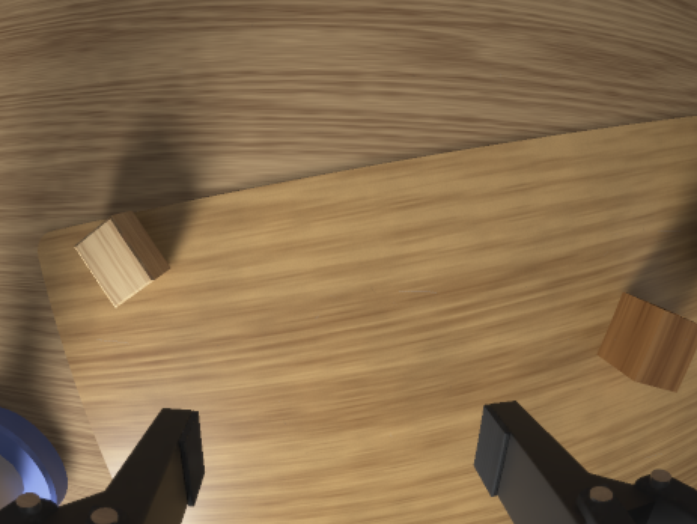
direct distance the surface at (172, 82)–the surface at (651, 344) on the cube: 29.1 centimeters
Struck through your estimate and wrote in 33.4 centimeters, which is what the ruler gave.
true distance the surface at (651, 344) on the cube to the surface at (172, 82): 33.4 centimeters
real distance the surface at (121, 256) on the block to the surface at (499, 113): 23.4 centimeters
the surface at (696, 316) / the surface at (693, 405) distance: 8.6 centimeters
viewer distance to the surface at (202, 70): 24.8 centimeters
